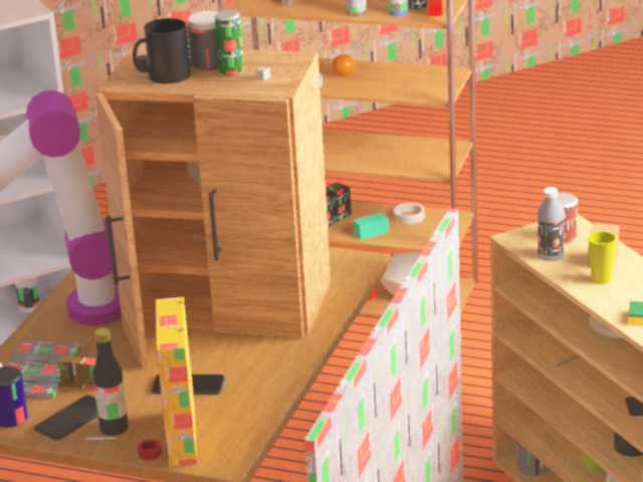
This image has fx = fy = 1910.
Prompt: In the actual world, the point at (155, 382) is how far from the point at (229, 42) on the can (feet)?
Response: 2.4 feet

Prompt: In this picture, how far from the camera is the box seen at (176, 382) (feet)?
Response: 12.2 feet

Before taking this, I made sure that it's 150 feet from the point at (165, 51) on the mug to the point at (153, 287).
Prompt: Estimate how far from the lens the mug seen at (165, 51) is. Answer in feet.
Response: 13.2 feet

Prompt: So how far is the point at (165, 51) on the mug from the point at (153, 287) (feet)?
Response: 150 feet can't be right. It looks like about 2.1 feet.

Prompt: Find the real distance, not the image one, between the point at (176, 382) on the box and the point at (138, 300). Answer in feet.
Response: 1.3 feet

